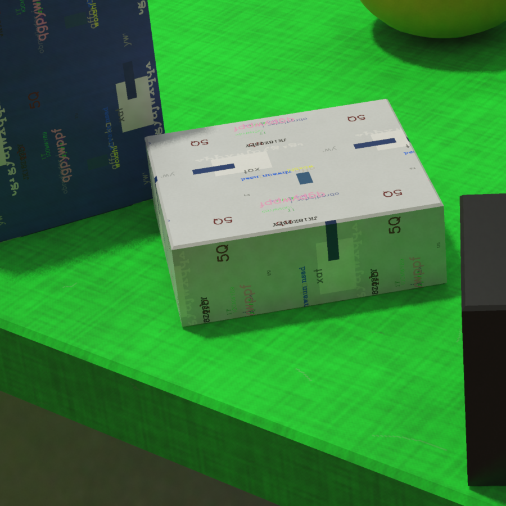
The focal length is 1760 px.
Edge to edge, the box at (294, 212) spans 8 centimetres.
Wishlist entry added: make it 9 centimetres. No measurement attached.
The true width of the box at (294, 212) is 8 centimetres.
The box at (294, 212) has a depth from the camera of 52 centimetres.
